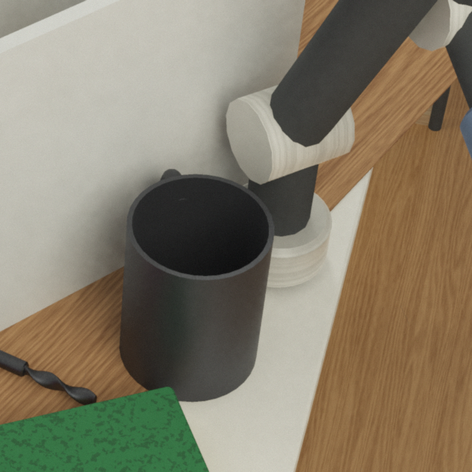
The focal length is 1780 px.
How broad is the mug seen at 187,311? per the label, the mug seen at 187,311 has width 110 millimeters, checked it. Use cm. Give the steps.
True size = 11.0 cm, as given
No estimate is needed, so the answer is 11.0 cm.
